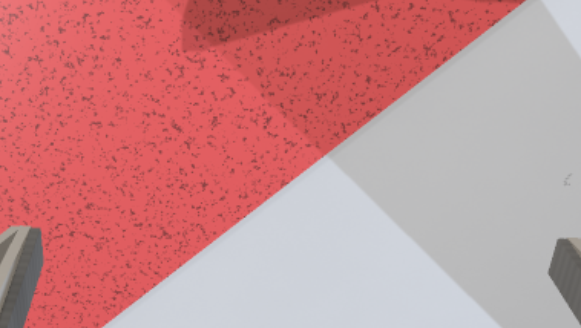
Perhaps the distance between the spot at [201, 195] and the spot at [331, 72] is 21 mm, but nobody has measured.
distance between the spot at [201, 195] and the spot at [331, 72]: 44 mm
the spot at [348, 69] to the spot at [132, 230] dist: 67 mm
